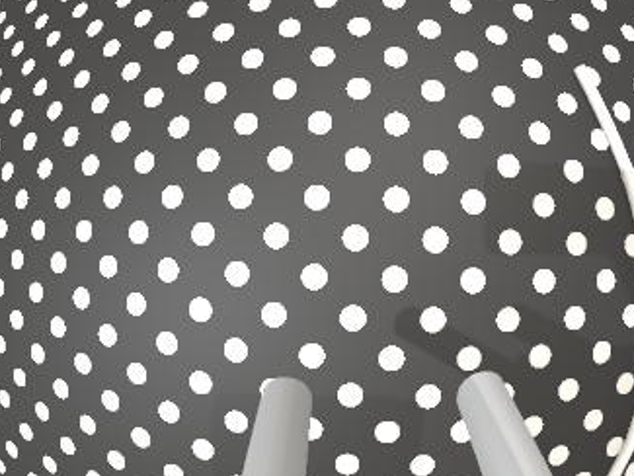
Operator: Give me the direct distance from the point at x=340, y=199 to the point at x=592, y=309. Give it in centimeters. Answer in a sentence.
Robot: The distance is about 12.1 cm.
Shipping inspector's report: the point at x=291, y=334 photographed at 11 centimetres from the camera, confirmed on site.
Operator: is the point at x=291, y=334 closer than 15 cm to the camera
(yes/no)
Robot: Yes
